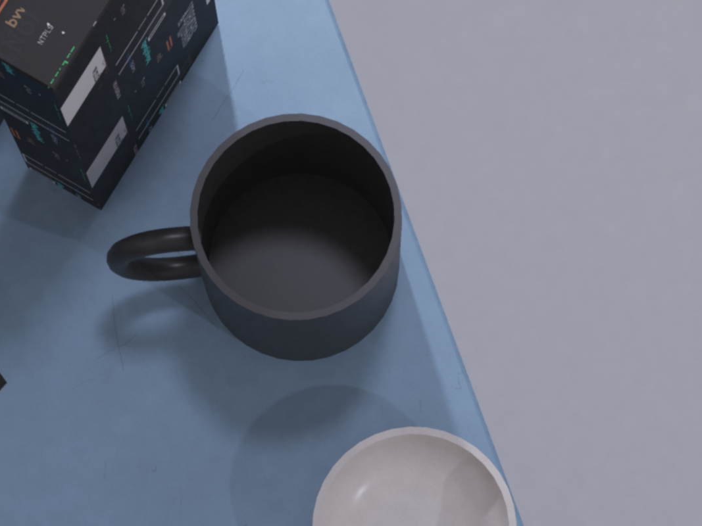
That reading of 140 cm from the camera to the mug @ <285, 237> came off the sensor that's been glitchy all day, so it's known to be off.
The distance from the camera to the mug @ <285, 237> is 119.6 cm.
